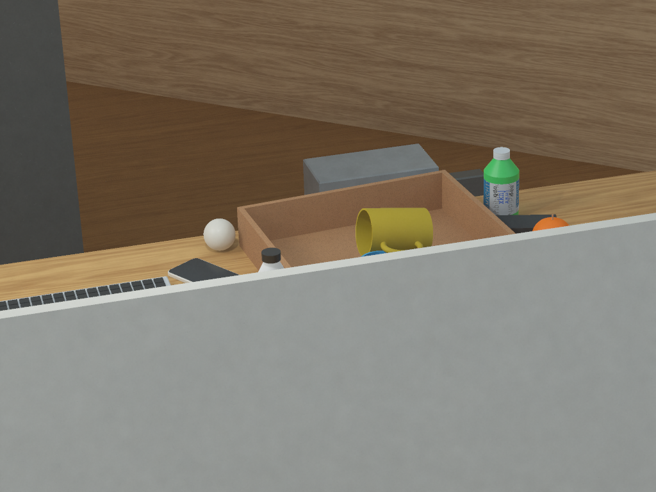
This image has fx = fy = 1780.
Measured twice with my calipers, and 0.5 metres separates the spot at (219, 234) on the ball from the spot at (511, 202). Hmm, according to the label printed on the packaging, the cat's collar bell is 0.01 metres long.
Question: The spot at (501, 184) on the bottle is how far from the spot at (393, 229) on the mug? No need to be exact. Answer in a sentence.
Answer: The direct distance between the spot at (393, 229) on the mug and the spot at (501, 184) on the bottle works out to 0.3 metres.

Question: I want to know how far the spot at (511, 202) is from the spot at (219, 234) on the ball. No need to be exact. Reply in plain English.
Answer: Straight-line distance, the spot at (219, 234) on the ball to the spot at (511, 202): 0.5 metres.

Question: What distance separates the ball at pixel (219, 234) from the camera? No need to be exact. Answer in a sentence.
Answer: The z-distance from the camera to the ball at pixel (219, 234) is 2.9 metres.

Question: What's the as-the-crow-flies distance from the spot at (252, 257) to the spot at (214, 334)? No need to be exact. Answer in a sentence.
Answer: As the crow flies, the spot at (252, 257) to the spot at (214, 334) is 0.9 metres.

